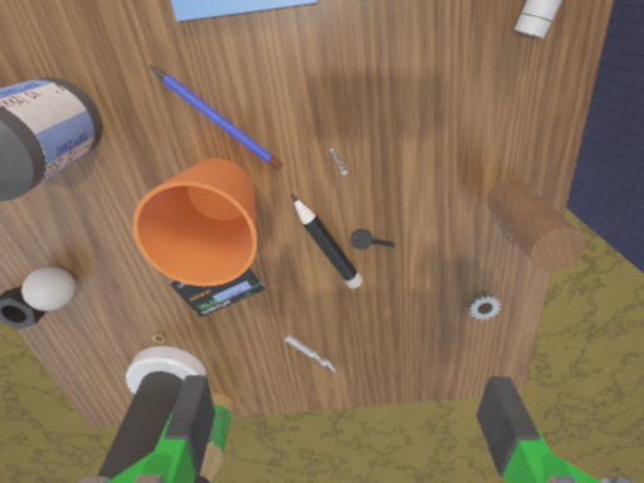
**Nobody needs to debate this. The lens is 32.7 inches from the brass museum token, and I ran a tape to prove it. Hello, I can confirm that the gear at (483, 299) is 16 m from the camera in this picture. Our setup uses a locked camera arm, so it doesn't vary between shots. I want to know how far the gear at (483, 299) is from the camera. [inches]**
16 m can't be right. It looks like about 16 inches.

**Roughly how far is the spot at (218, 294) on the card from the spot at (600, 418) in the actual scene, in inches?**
90 inches.

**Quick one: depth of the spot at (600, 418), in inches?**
76.1 inches.

